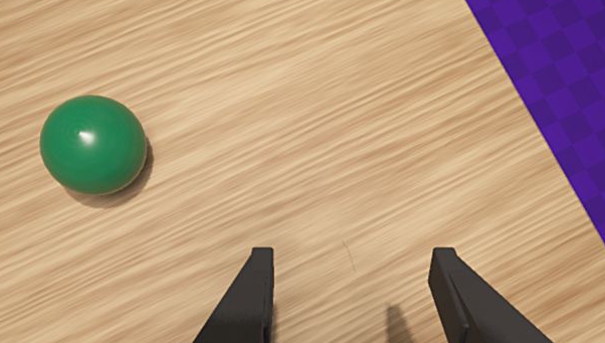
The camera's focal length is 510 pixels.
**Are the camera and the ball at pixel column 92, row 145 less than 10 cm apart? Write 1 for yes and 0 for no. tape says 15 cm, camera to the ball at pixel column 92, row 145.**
0

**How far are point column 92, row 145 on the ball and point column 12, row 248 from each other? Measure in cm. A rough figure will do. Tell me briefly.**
6 cm

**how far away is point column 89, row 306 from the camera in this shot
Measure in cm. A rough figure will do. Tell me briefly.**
That's 17 cm.

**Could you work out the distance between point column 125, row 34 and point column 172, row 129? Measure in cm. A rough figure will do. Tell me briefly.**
I get 4 cm.

